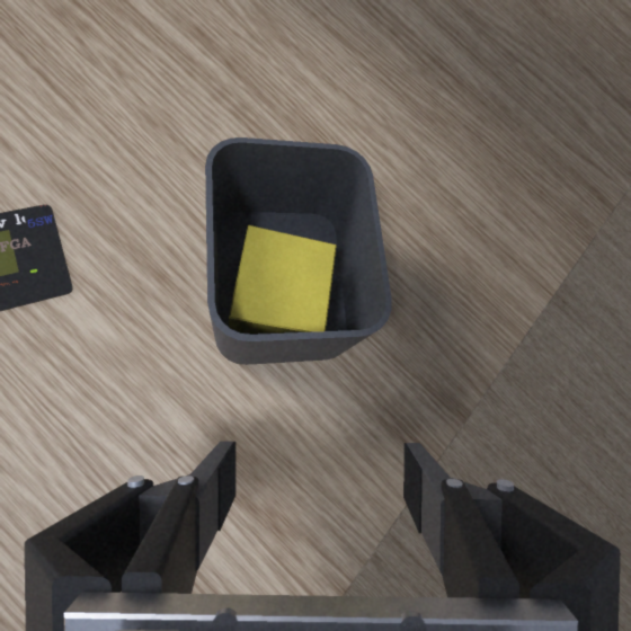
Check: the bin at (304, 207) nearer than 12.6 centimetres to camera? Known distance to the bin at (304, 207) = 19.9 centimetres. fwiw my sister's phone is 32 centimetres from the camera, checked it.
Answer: no
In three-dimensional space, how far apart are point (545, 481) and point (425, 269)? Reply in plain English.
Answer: It comes to 114.4 centimetres.
